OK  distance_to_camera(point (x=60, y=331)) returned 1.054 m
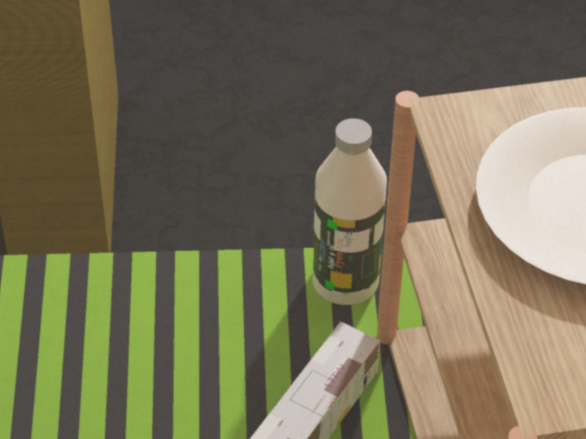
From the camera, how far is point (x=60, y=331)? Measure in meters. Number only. 1.054
